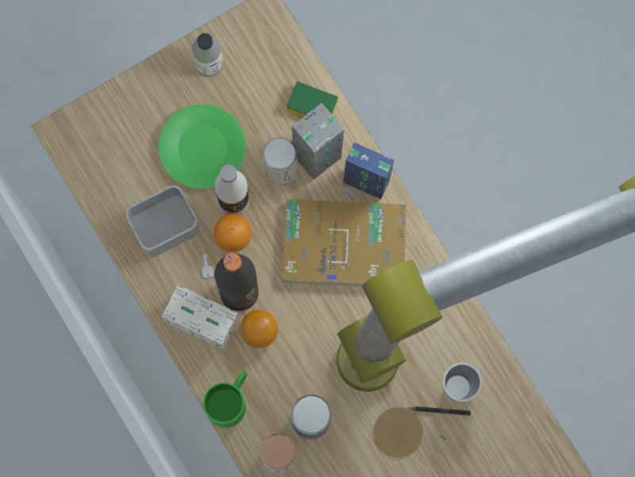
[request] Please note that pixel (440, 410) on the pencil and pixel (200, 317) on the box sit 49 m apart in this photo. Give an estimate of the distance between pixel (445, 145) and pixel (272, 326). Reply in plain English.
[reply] Just about 103 cm.
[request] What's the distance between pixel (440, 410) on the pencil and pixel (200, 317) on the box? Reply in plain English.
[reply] About 49 cm, going by the photo. Is 49 m a typo?
